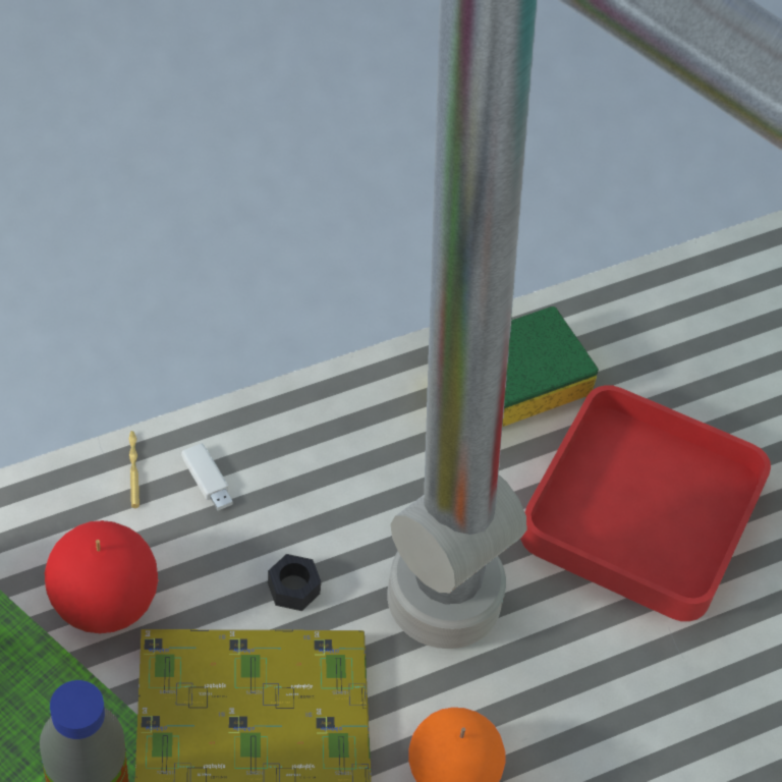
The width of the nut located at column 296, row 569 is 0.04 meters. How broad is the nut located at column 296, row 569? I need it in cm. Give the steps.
True span ≈ 4.0 cm (given)
No estimate is needed, so the answer is 4.0 cm.
